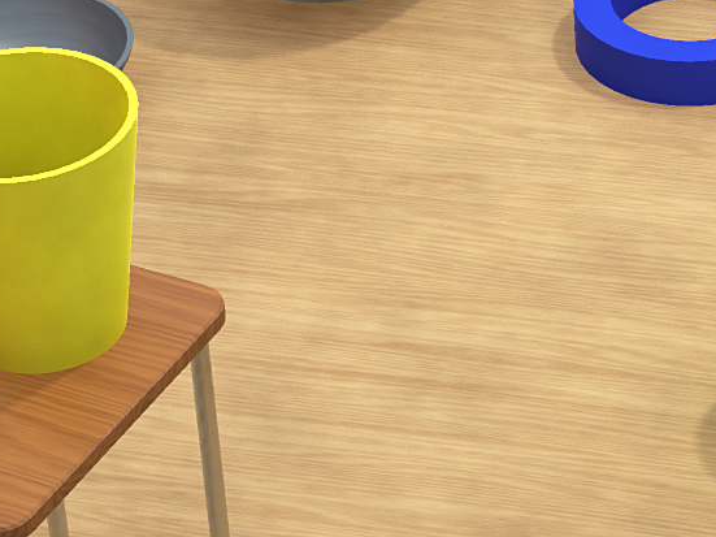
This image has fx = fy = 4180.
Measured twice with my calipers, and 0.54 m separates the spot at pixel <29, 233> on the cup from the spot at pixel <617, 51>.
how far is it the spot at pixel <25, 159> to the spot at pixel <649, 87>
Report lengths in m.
0.49 m
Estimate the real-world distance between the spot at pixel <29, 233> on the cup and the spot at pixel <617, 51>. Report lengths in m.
0.54 m
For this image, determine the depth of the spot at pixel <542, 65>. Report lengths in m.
1.93 m
